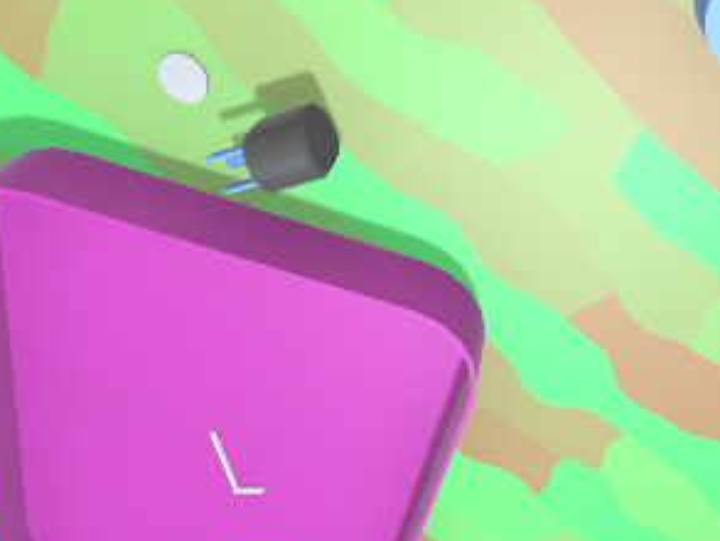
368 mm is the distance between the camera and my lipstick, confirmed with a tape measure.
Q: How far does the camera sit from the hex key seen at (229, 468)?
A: 424 mm.
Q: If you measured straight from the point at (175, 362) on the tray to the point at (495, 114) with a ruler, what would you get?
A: 198 mm.
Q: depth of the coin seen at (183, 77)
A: 319 mm.
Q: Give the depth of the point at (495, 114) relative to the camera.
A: 297 mm.
